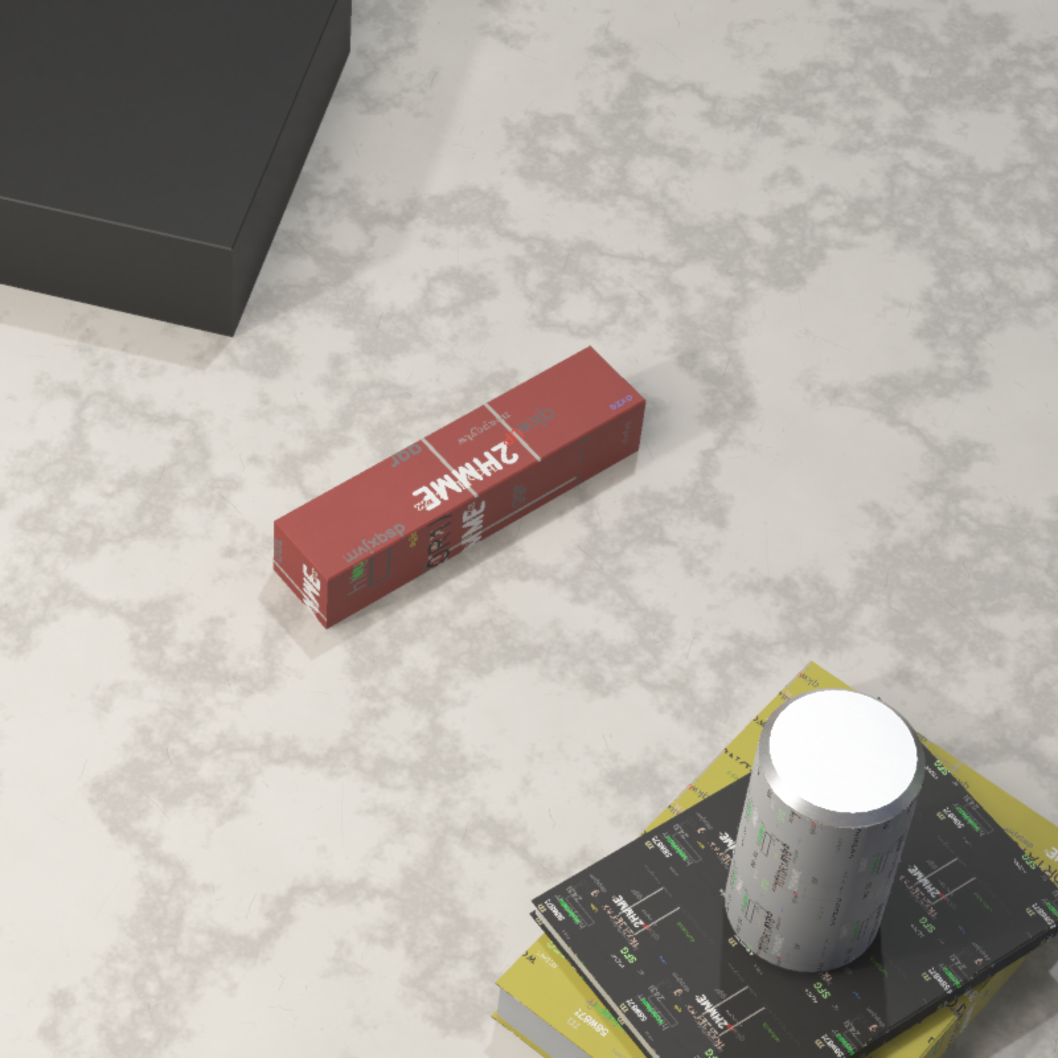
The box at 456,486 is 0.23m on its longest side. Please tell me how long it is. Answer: 0.23m
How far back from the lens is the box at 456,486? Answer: 1.77m
